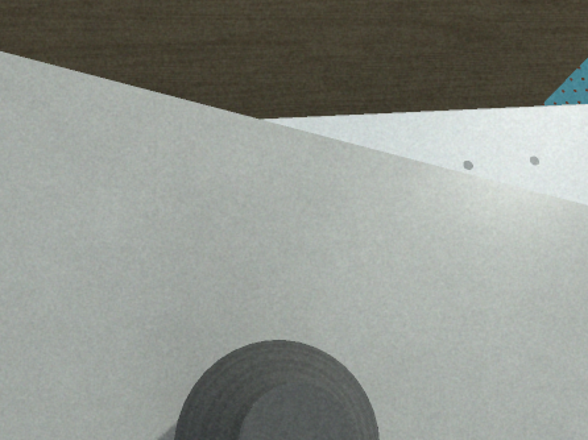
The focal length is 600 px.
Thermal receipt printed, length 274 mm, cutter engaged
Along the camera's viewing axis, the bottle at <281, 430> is 156 mm out.
